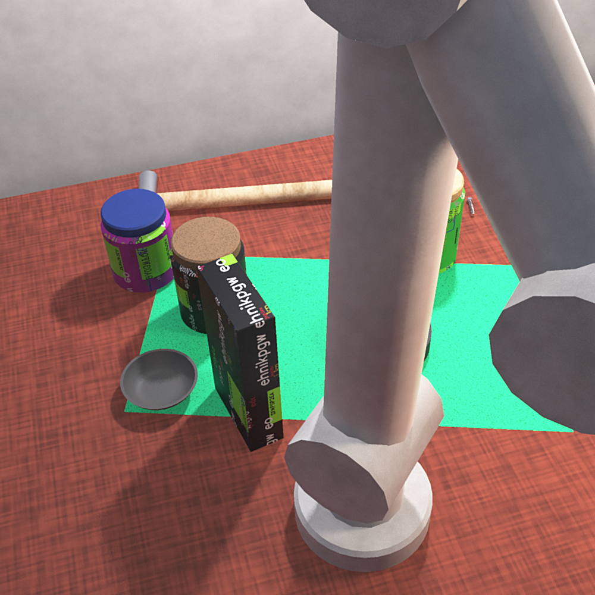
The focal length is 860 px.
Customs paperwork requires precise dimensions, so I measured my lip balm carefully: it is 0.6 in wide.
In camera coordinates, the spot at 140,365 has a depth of 37.5 in.
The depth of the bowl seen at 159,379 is 37.4 in.
